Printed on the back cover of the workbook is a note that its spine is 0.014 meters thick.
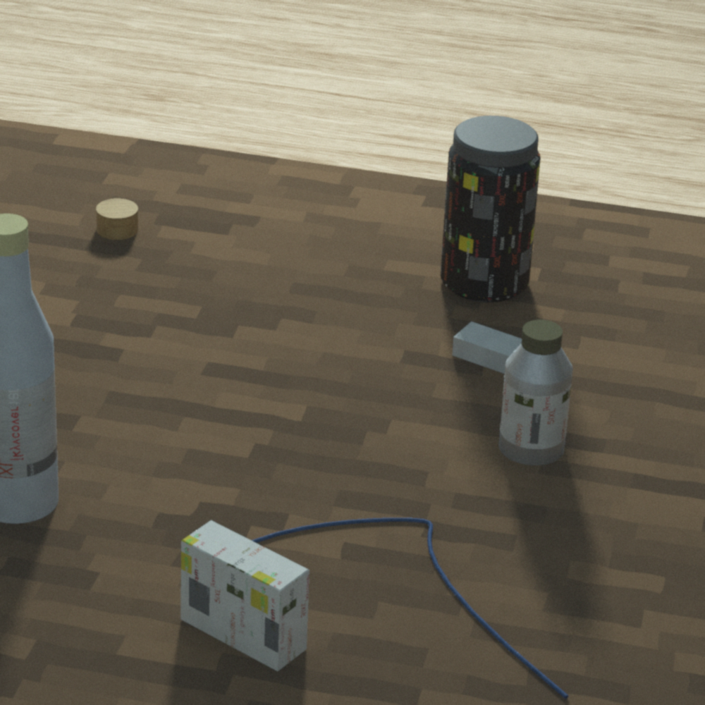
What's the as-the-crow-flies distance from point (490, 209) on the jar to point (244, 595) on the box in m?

0.51 m

